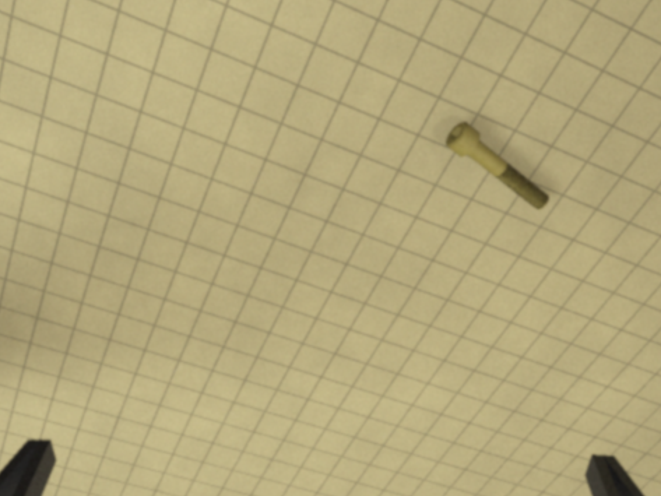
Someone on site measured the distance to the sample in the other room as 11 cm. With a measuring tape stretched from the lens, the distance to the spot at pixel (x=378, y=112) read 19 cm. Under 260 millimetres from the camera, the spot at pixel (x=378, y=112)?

Yes.

